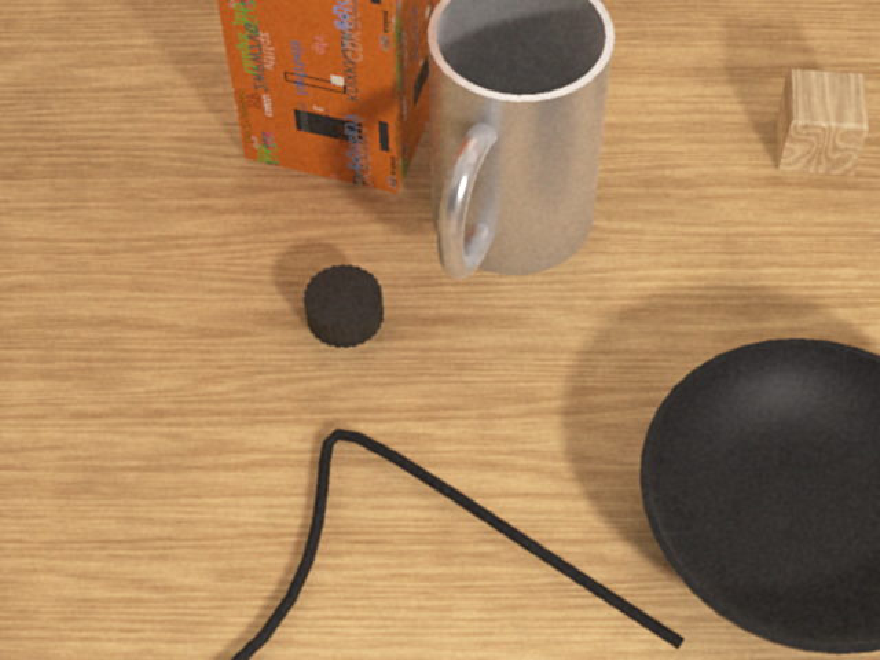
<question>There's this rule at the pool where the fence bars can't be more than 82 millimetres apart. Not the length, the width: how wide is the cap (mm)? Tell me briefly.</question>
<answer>The cap measures 31 millimetres across.</answer>
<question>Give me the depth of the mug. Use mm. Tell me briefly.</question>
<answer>Measured from the camera, the mug is 542 millimetres away.</answer>
